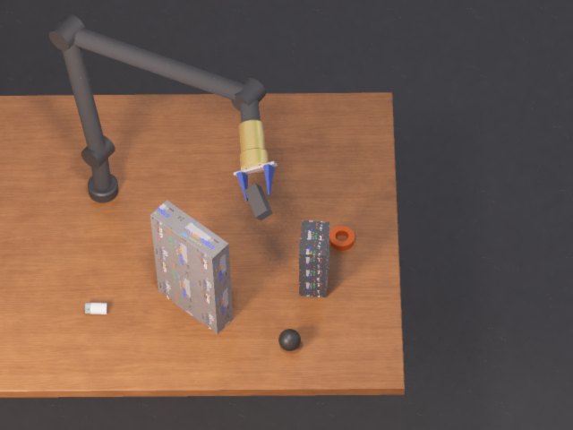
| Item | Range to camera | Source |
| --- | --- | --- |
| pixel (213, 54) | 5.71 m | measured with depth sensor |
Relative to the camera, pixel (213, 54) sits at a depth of 5.71 m.
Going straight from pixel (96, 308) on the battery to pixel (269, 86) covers 1.56 m.
